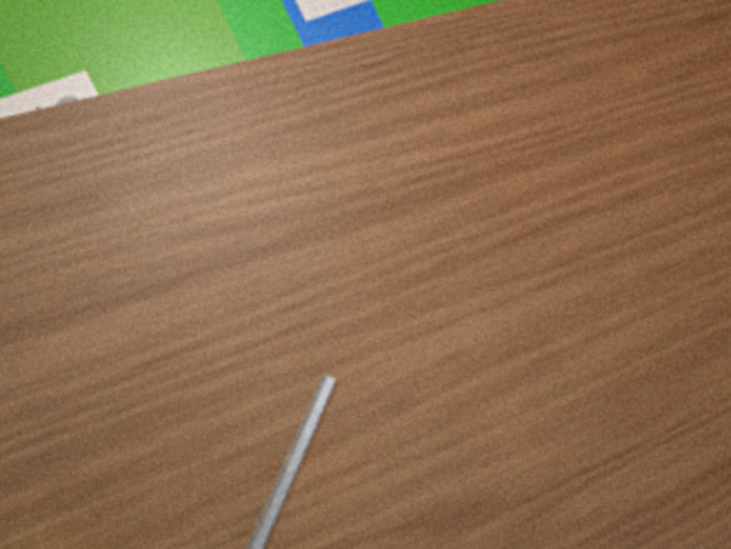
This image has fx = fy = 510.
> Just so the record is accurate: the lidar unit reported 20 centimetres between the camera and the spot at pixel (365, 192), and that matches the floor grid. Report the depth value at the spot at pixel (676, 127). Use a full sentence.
The camera is separated from the spot at pixel (676, 127) by 25 centimetres.
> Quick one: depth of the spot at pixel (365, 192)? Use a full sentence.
Relative to the camera, the spot at pixel (365, 192) sits at a depth of 20 centimetres.
